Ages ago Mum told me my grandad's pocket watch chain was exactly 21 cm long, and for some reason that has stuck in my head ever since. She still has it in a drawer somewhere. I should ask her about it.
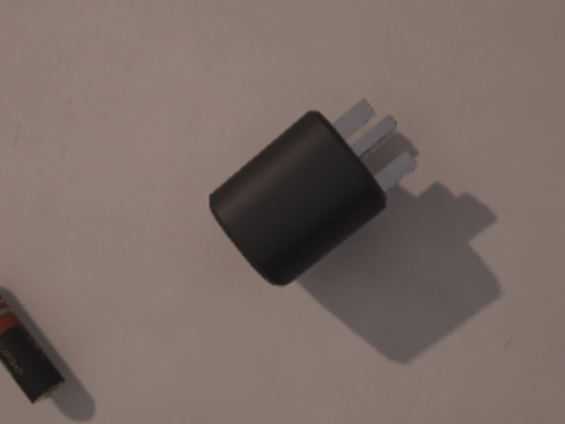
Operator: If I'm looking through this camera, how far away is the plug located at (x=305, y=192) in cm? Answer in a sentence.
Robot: It's roughly 16.2 cm from the lens.
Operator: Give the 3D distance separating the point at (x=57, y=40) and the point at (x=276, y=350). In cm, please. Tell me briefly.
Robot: Around 14.3 cm.
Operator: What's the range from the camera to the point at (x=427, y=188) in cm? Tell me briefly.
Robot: Somewhere near 20.1 cm.
